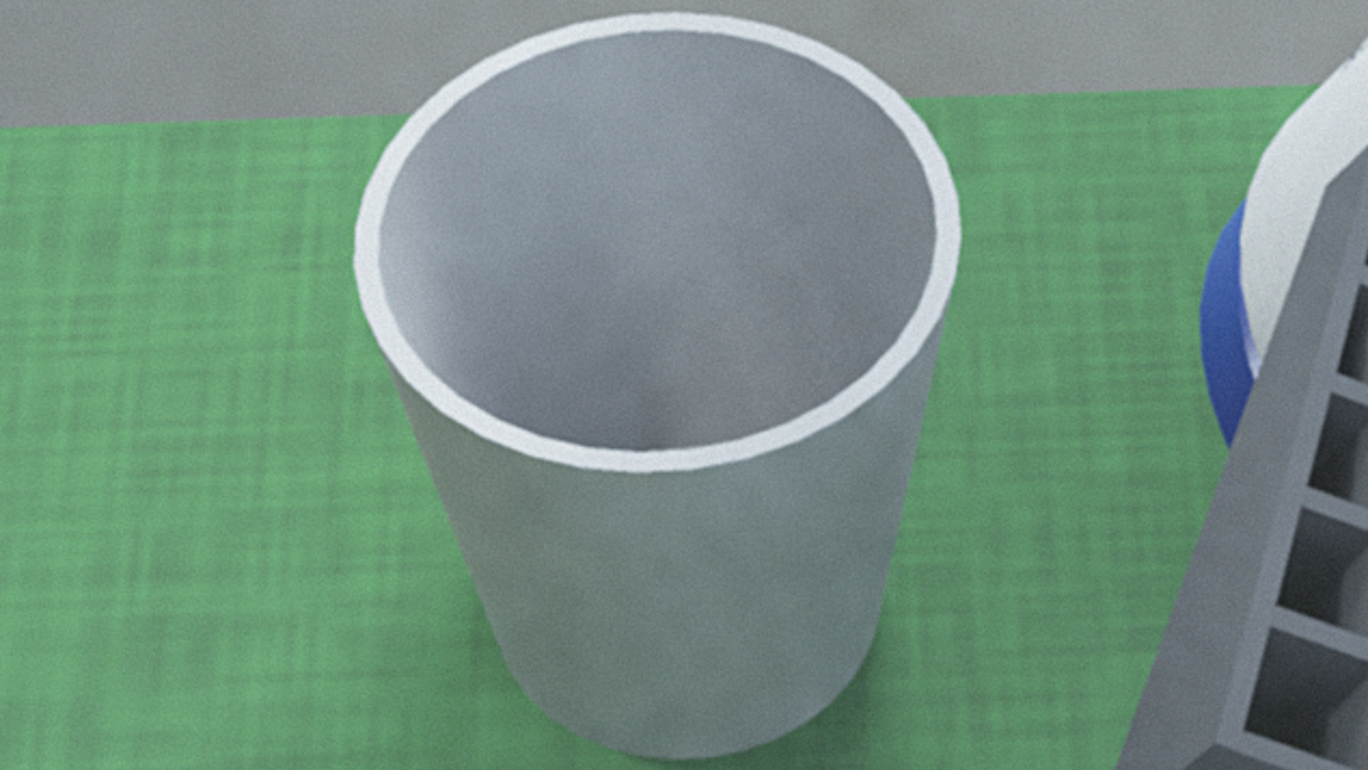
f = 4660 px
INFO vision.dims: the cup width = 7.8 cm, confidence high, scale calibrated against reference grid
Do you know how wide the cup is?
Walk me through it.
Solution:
Real span ≈ 7.8 cm, as given
No estimate is needed, so the answer is 7.8 cm.
